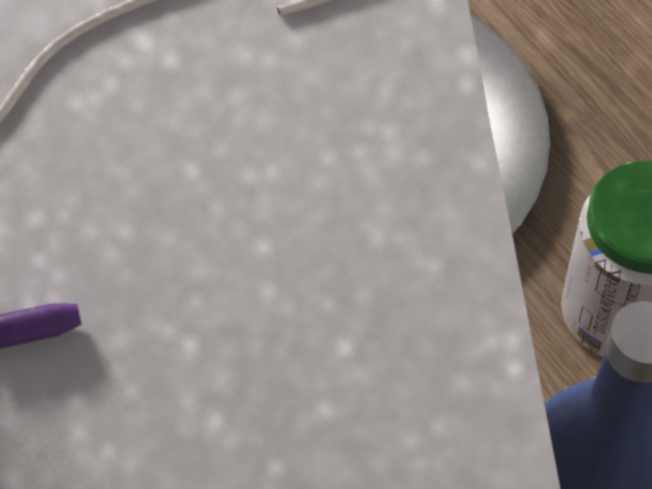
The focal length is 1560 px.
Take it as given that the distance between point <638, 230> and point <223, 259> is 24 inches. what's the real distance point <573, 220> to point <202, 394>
31.7 inches
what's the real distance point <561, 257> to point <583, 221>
5.3 inches
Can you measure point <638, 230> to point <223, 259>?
24 inches
